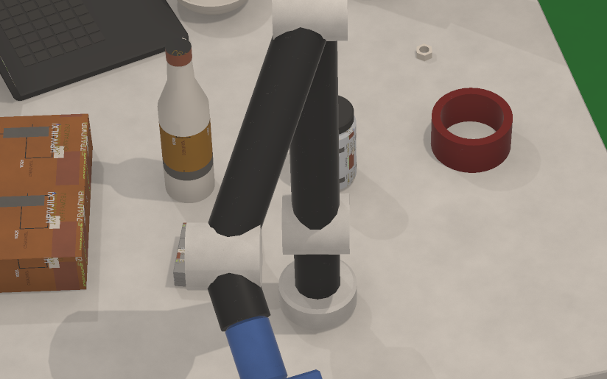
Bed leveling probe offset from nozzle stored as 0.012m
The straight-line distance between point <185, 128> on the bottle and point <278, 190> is 0.17m.
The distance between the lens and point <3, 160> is 2.62m.
